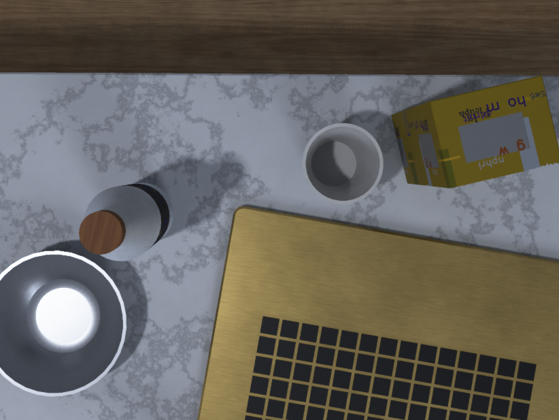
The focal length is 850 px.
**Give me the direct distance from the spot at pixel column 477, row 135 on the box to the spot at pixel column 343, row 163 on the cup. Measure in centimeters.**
19.3

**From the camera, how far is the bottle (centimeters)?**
61.7

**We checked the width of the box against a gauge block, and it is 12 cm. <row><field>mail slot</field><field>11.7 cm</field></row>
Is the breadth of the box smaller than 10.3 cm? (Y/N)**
N.

